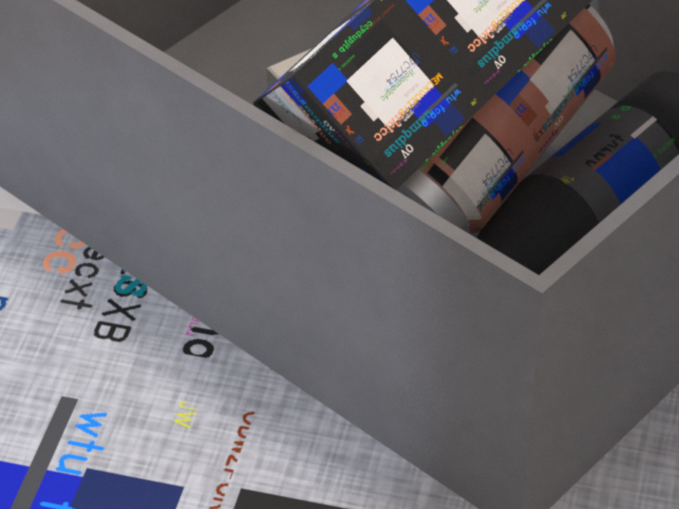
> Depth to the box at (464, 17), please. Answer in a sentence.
It's about 101 centimetres away.
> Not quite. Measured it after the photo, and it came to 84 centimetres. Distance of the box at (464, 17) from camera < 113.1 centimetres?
yes
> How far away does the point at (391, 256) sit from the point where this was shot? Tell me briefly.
81.5 centimetres.
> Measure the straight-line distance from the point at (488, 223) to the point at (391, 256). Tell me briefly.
Straight line: 12.7 centimetres.
